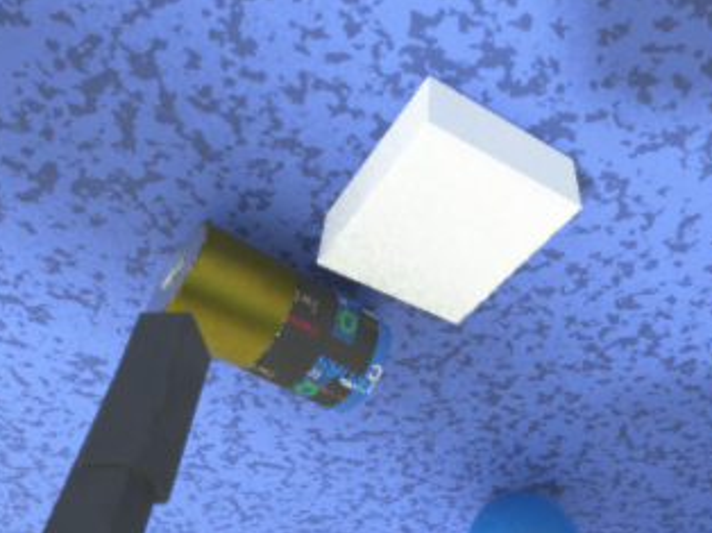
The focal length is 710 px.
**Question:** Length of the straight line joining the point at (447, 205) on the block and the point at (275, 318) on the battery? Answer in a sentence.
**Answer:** As the crow flies, the point at (447, 205) on the block to the point at (275, 318) on the battery is 48 mm.

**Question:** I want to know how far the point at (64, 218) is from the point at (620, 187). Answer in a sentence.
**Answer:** A straight line from the point at (64, 218) to the point at (620, 187) would be 125 mm long.

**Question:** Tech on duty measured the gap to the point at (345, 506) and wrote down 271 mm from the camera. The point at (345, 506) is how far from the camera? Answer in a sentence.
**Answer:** The z-distance from the camera to the point at (345, 506) is 271 mm.

